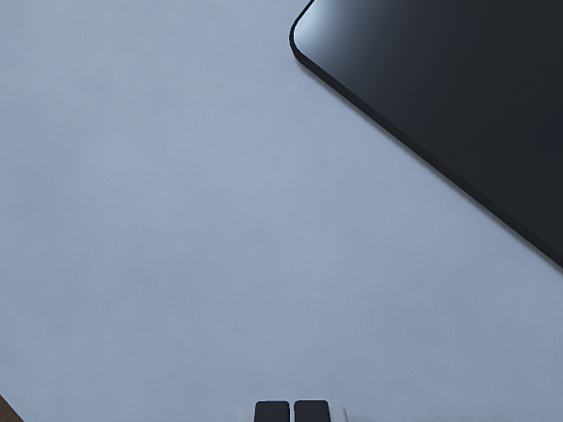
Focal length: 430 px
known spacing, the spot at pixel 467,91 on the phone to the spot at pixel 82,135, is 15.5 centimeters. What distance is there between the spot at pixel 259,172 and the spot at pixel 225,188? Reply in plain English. 1.5 centimeters
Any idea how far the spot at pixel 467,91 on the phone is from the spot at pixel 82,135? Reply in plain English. It comes to 15.5 centimeters.
